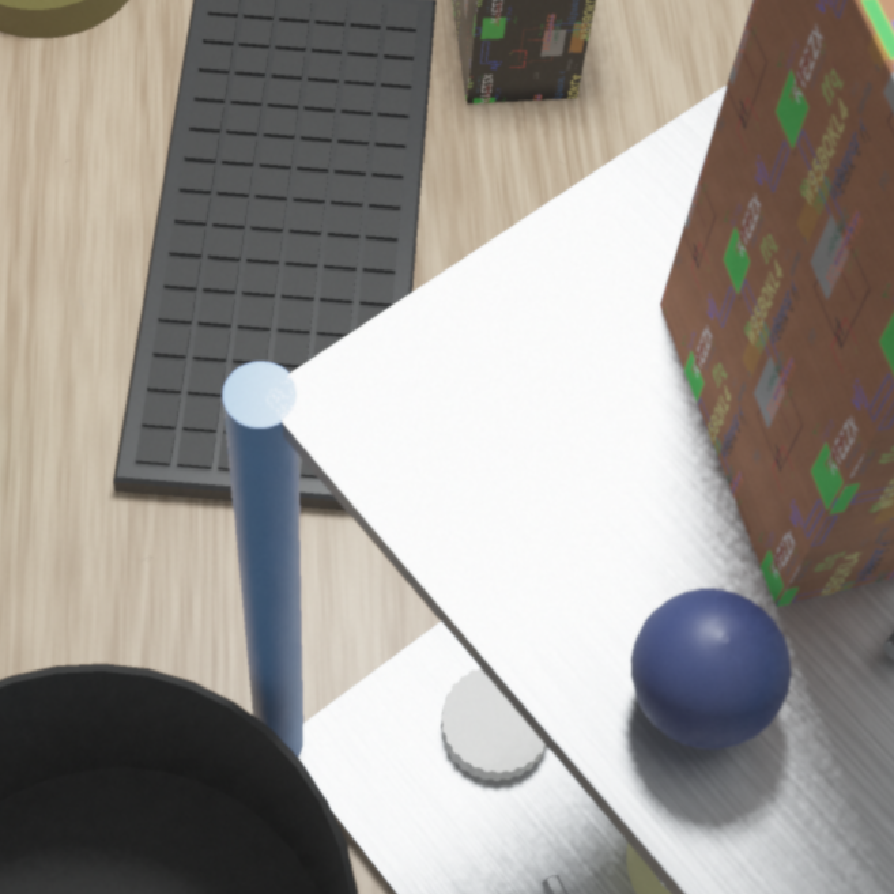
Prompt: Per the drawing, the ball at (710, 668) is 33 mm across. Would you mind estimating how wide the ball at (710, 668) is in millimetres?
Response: 33 millimetres

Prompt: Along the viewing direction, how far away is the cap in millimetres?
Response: 673 millimetres

